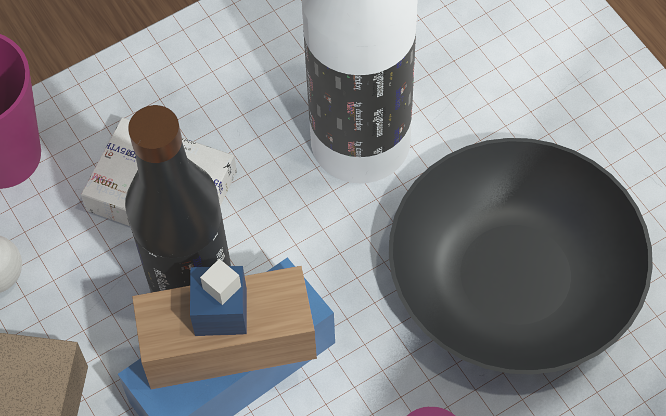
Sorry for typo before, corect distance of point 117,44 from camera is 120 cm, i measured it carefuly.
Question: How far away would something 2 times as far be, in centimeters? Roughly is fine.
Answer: 240 cm

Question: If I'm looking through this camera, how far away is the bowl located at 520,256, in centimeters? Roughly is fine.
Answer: 110 cm

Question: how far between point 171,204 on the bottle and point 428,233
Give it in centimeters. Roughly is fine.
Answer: 23 cm

